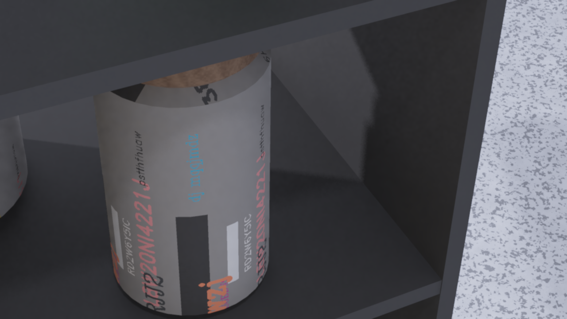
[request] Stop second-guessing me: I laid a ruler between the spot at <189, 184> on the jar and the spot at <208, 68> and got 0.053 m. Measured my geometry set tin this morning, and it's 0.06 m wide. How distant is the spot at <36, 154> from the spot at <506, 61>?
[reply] 2.172 m
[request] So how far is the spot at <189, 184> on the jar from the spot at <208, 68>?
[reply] 0.053 m
